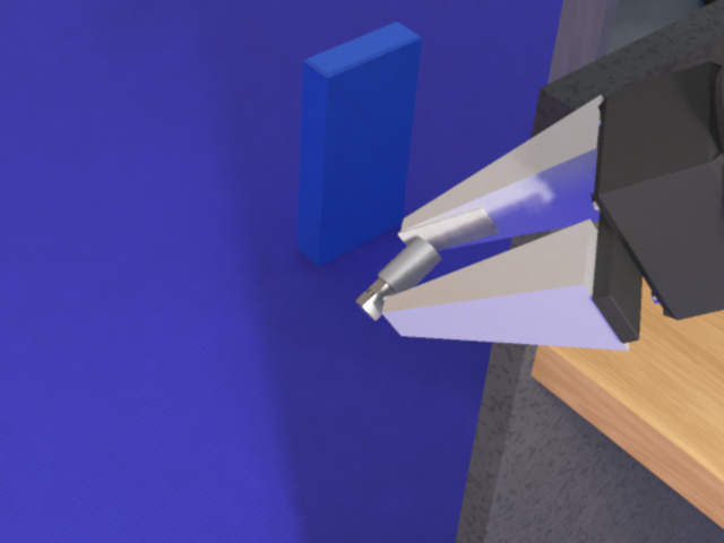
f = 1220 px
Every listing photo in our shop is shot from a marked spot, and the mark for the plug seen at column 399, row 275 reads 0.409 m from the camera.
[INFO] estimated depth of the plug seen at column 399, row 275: 0.409 m
